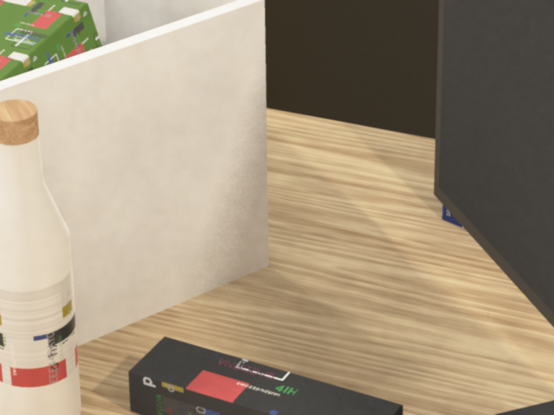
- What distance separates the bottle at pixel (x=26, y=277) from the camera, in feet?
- ~4.7 feet
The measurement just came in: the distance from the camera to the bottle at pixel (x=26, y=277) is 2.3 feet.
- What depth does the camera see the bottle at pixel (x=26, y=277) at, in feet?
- 2.3 feet
